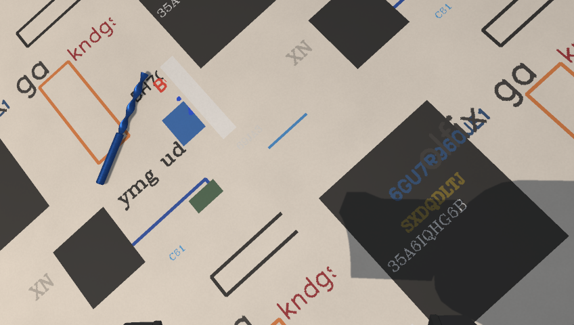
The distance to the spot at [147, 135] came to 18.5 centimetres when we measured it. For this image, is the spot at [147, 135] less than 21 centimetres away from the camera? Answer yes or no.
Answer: yes
